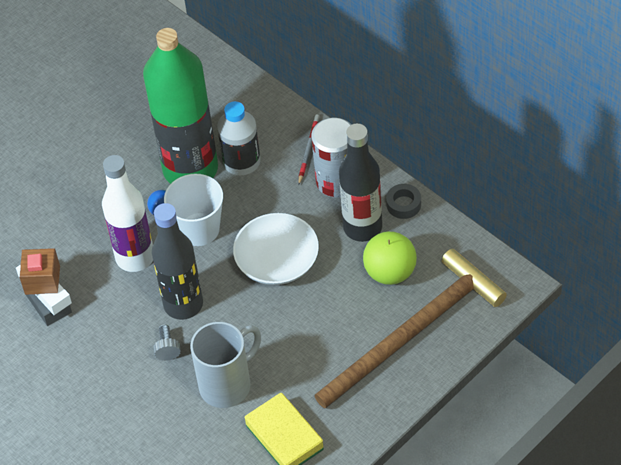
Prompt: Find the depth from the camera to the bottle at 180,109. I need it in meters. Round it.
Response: 2.9 metres.

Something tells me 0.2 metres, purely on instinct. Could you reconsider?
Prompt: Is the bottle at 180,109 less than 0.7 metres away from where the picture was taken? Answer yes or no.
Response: No.

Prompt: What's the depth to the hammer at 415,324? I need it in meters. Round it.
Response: 2.9 metres.

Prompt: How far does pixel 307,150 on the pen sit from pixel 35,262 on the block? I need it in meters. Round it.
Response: 0.5 metres.

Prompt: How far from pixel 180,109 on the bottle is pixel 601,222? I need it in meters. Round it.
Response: 0.9 metres.

